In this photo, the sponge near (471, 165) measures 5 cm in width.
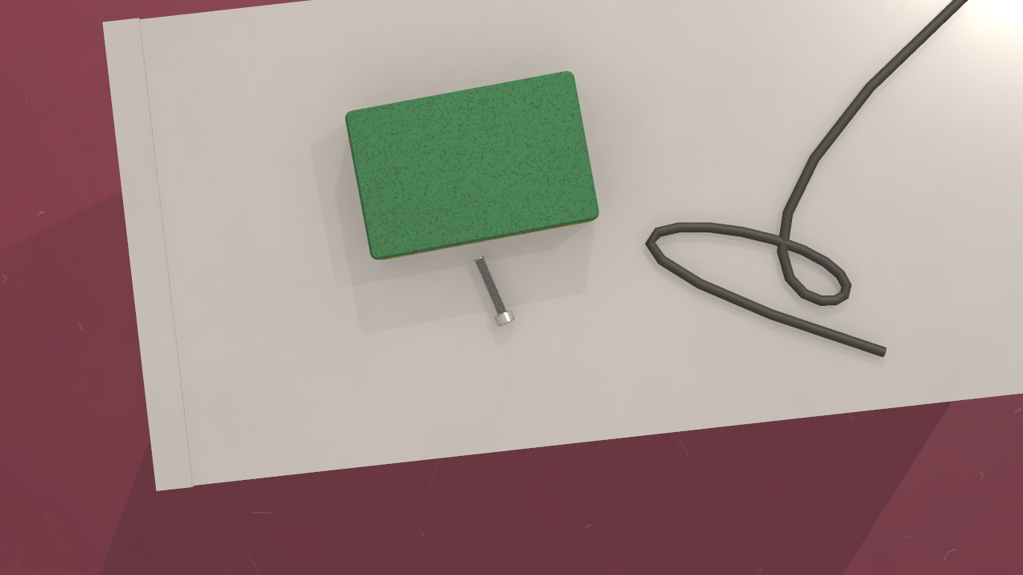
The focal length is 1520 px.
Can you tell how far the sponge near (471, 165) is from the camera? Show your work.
Physical size ≈ 5.0 cm (as stated)
Edges: (458, 91), (486, 240)
Size in the image = √((486 - 458)² + (240 - 91)²) = 152 px
Depth = focal length · physical size / size in the image = 1520 · 5.0 / 152 = 50.0 cm
